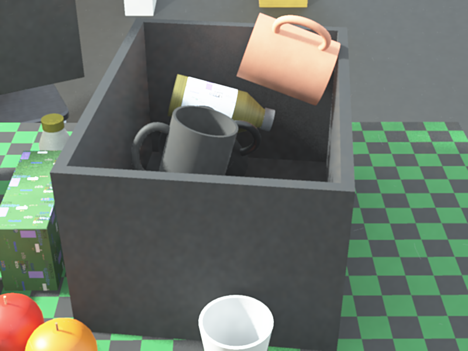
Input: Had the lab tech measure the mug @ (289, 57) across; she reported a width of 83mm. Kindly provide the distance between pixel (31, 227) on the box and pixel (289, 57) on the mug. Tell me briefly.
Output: I get 281mm.
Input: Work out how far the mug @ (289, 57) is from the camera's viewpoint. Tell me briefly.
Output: 700mm.
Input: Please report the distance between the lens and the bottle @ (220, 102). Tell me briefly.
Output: That's 724mm.
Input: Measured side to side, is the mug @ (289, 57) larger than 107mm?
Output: No.
